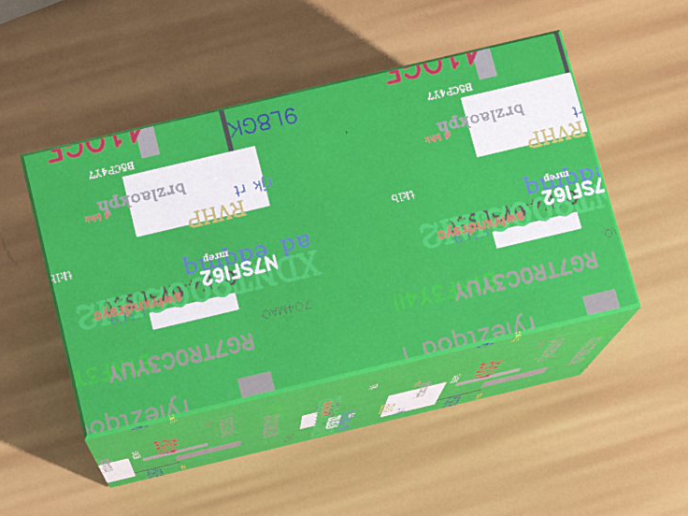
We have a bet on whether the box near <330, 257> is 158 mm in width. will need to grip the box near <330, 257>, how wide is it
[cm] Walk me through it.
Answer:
Depth ≈ 40.6 cm
Edge pixels: (58, 322), (608, 195)
Size in the image = sqrt((608 - 58)^2 + (322 - 195)^2) = 564 px
Focal length ≈ 1940 px
Physical size = depth * size in the image / focal length = 40.6 * 564 / 1940 = 11.8 cm
